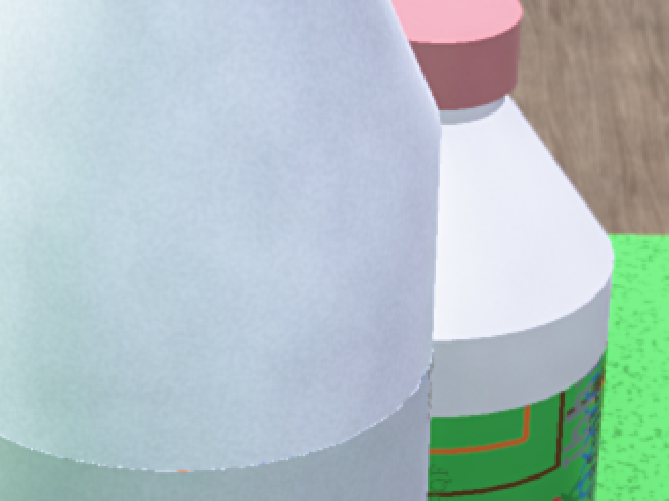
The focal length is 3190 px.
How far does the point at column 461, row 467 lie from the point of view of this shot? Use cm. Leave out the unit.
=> 57.3
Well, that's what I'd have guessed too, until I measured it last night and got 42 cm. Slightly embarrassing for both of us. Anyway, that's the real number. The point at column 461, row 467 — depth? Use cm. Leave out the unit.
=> 42
